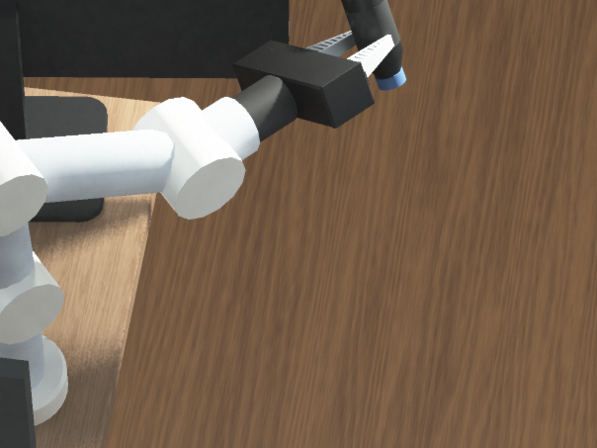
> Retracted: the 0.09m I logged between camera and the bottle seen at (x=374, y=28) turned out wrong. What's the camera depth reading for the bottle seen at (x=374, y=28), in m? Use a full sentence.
Relative to the camera, the bottle seen at (x=374, y=28) sits at a depth of 4.07m.
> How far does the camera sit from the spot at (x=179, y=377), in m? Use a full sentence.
The z-distance from the camera to the spot at (x=179, y=377) is 5.28m.
